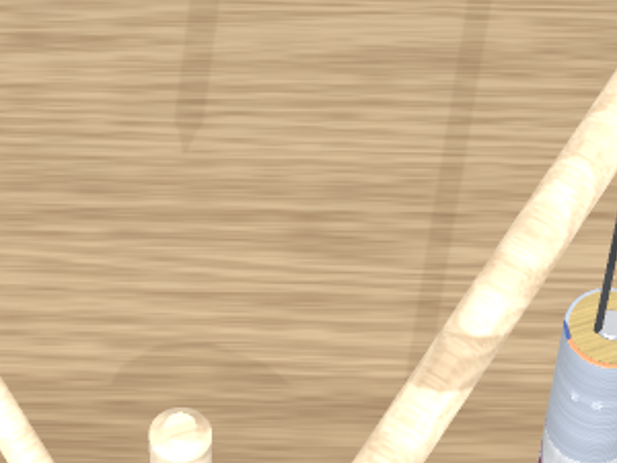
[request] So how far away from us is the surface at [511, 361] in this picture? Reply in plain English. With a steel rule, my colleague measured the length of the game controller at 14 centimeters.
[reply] The z-distance from the camera to the surface at [511, 361] is 166.5 centimeters.
